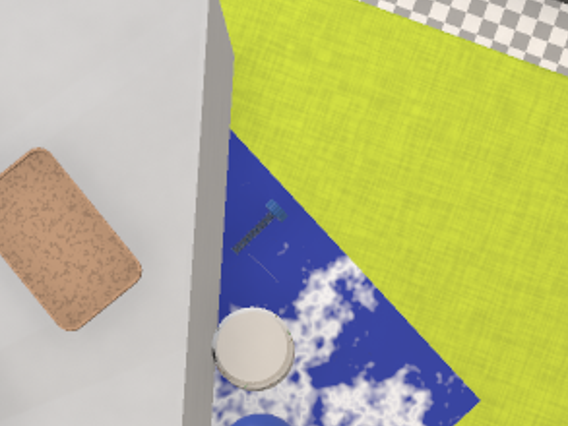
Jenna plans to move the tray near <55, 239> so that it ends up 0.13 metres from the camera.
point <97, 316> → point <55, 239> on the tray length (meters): 0.06
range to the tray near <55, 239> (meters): 2.63
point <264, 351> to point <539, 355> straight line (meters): 0.24
